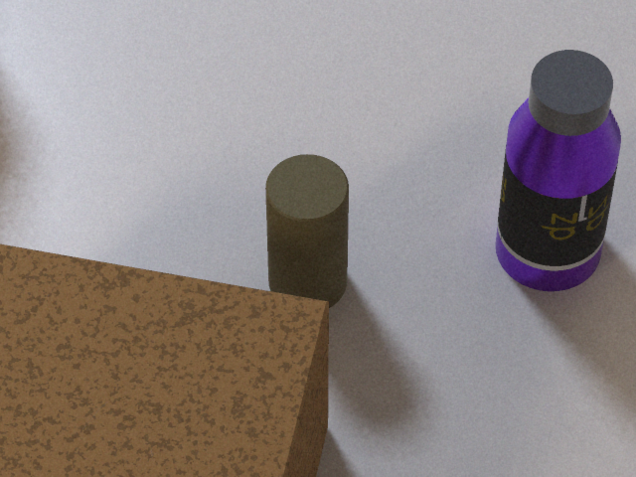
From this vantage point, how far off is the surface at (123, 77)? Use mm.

988

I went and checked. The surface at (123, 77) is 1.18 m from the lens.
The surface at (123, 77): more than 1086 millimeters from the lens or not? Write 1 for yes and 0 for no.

1

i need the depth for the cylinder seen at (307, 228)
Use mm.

1040

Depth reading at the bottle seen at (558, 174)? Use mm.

1031

